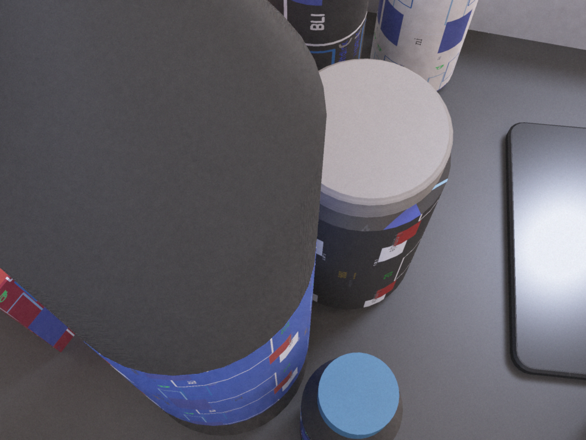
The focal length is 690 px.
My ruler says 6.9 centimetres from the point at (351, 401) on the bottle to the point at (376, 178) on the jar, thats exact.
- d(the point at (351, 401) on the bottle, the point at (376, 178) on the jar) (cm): 6.9
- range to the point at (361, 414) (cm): 20.9
